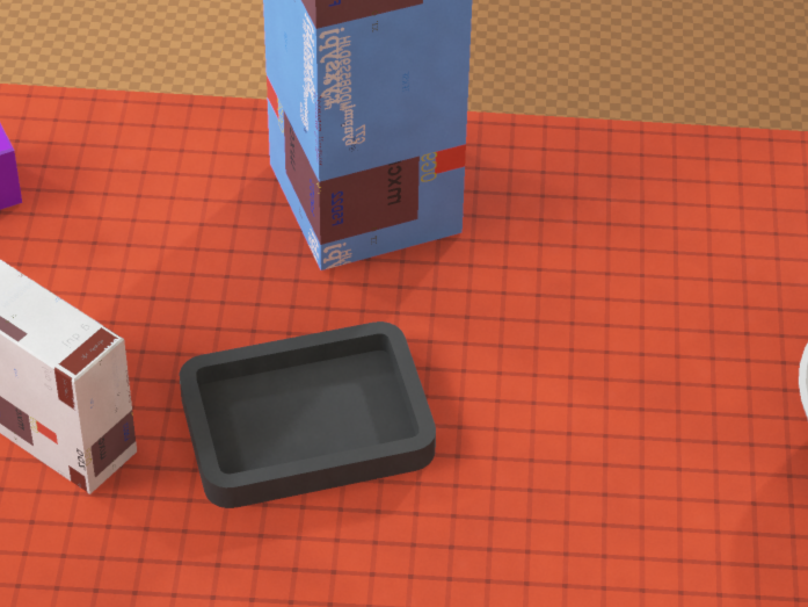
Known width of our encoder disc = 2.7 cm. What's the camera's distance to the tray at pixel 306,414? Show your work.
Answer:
Physical span ~ 10.2 cm
Edges: (190, 437), (423, 389)
Span in pixels = sqrt((423 - 190)**2 + (437 - 389)**2) = 238 px
Focal length ~ 2320 px
Distance = focal length * physical span / span in pixels = 2320 * 10.2 / 238 = 99.4 cm
